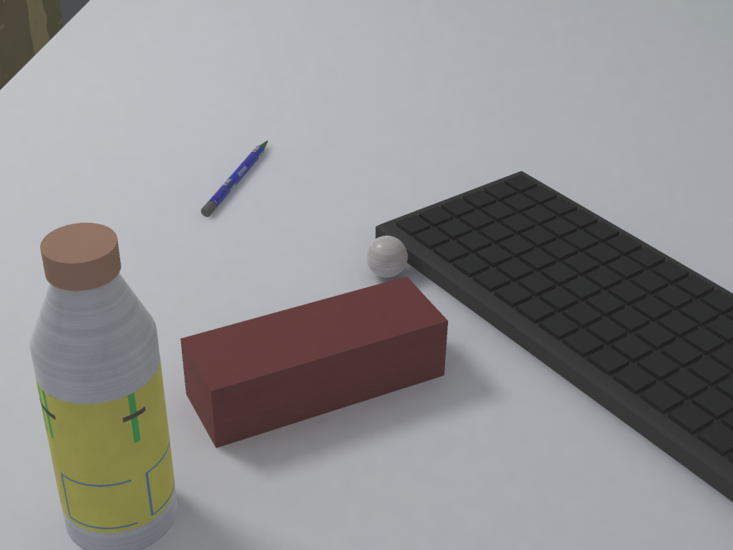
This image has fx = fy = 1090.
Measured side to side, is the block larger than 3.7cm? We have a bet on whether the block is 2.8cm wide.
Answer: Yes
